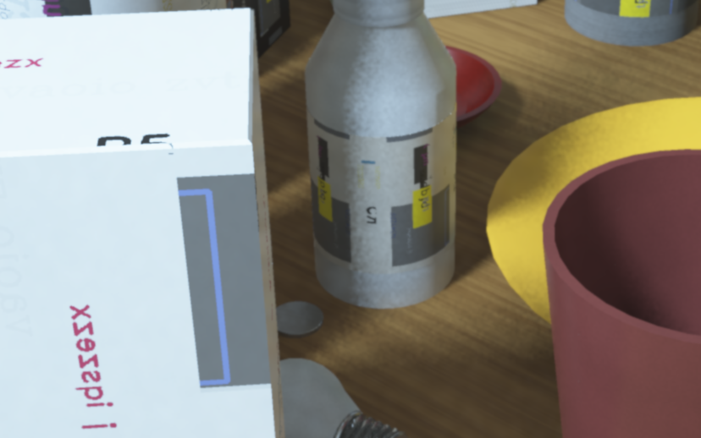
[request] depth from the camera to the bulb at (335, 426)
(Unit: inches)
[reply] 16.9
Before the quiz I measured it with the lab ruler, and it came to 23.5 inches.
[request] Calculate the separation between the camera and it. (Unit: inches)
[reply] 23.5
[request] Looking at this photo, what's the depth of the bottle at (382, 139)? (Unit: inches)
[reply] 26.1
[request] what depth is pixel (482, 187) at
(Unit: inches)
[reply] 31.7
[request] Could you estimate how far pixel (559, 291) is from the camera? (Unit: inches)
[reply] 19.3
